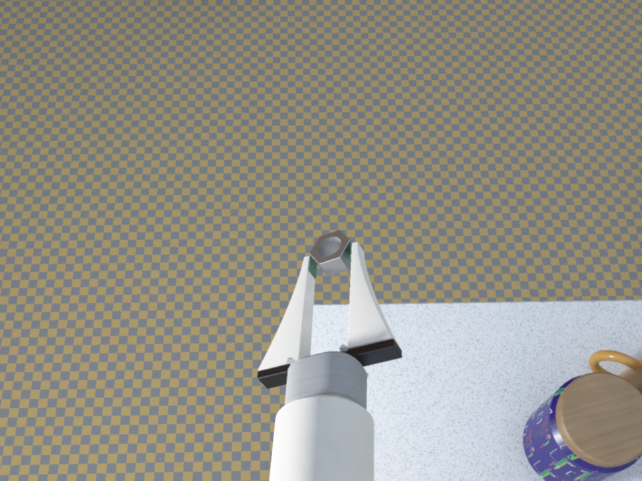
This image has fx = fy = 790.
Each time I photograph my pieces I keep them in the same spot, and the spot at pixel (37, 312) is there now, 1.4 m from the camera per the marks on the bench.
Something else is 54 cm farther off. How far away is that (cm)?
194
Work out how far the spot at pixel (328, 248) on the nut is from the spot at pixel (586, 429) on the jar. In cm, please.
25.1
